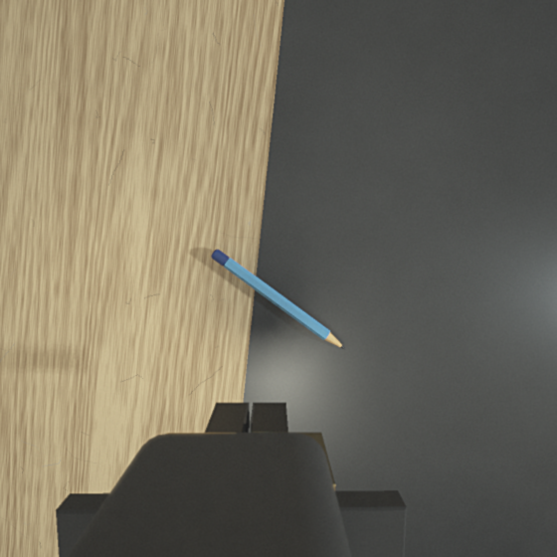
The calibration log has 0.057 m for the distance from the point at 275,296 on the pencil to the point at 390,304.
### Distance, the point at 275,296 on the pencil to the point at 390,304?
0.057 m.

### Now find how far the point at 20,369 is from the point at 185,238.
0.105 m.

